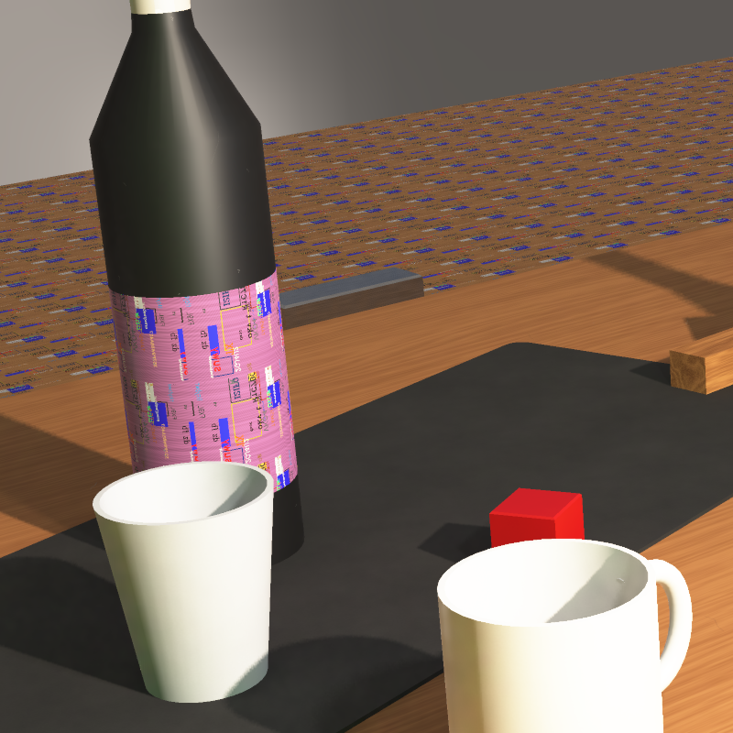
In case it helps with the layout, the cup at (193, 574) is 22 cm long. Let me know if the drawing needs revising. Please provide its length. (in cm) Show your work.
True size ≈ 22.0 cm (from the question)
No estimate is needed, so the answer is 22.0 cm.
